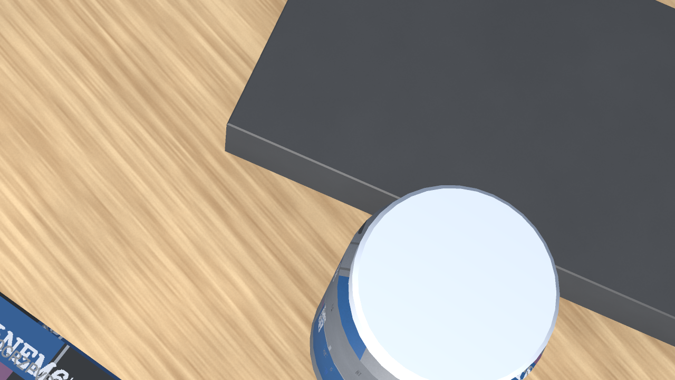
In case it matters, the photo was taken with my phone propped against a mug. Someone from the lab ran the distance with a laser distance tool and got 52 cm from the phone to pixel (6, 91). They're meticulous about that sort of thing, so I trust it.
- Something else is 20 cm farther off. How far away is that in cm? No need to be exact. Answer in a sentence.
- It works out to 72 cm.
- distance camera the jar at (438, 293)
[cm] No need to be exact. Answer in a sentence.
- The camera is 38 cm from the jar at (438, 293).
